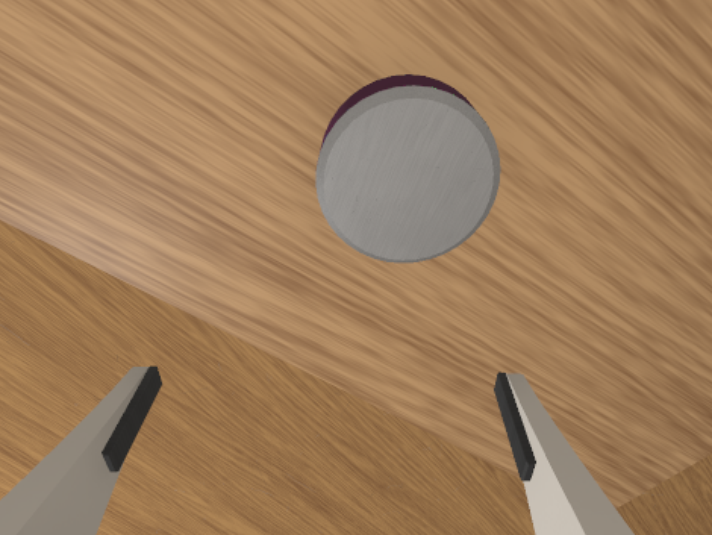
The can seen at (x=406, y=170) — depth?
Seen from the camera, the can seen at (x=406, y=170) lies at a depth of 0.217 m.

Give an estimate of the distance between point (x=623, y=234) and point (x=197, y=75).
Taking depth into account, point (x=623, y=234) and point (x=197, y=75) are 0.239 m apart.

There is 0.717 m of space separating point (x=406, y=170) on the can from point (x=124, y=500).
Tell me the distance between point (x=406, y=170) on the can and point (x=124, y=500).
The 3D distance between point (x=406, y=170) on the can and point (x=124, y=500) comes to 0.717 m.

